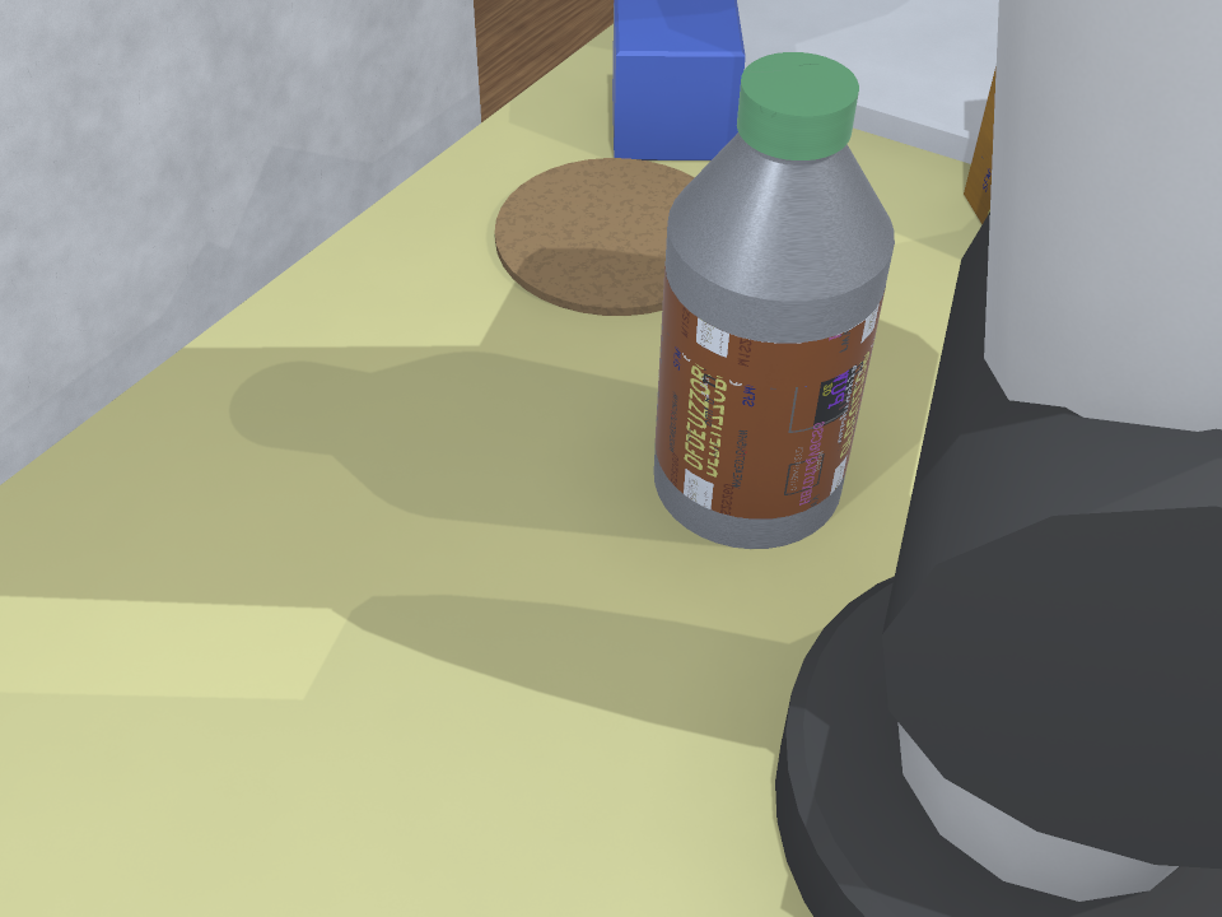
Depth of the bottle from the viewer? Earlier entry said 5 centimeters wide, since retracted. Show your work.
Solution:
Real span ≈ 6.1 cm
Edge pixels: (665, 278), (877, 321)
Apparent span = sqrt((877 - 665)^2 + (321 - 278)^2) = 216 px
Focal length ≈ 1340 px
Depth = focal length * real span / apparent span = 1340 * 6.1 / 216 = 37.8 cm
